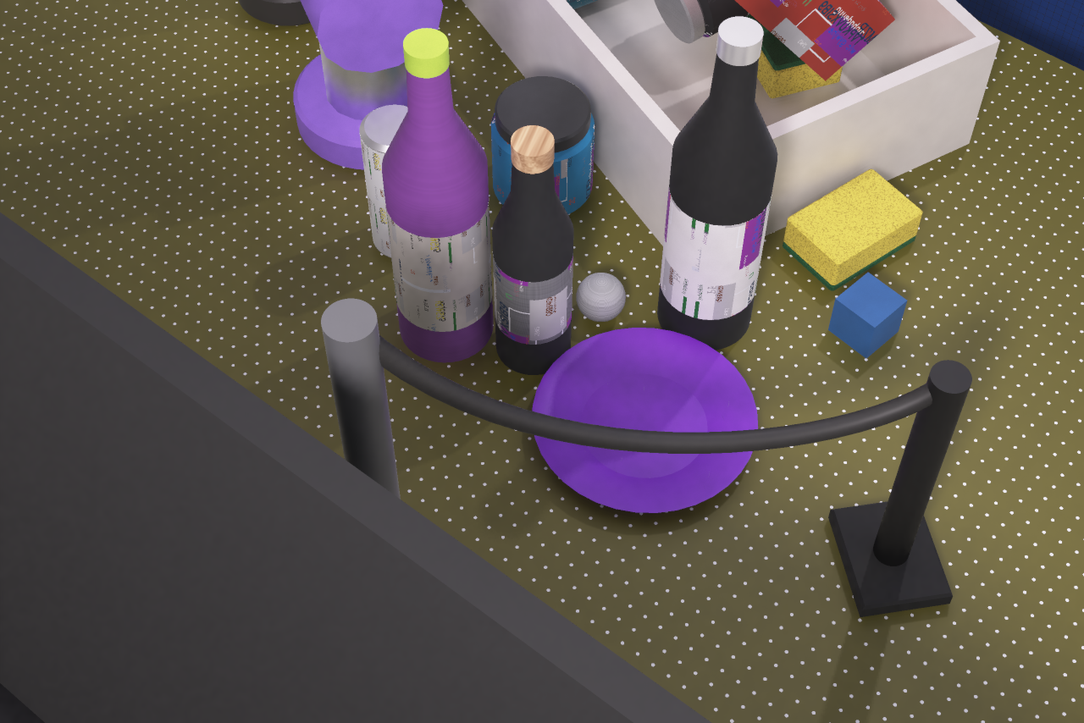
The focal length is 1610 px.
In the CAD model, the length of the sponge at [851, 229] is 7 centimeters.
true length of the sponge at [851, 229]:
7 centimeters.
